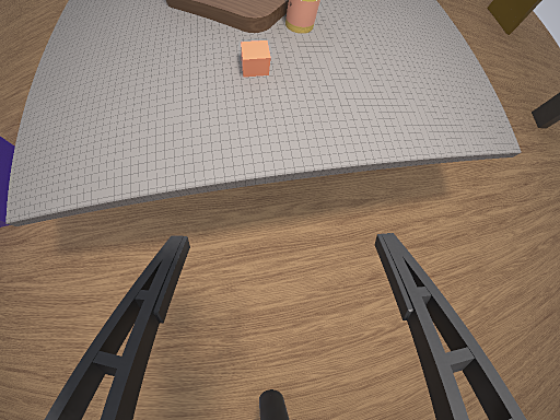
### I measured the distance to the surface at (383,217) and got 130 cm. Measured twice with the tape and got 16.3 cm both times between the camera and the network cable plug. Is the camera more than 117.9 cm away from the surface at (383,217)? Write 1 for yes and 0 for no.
1

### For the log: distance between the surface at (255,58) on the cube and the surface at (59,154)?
39.7 cm

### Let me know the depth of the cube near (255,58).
41.1 cm

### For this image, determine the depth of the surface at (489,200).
140.3 cm

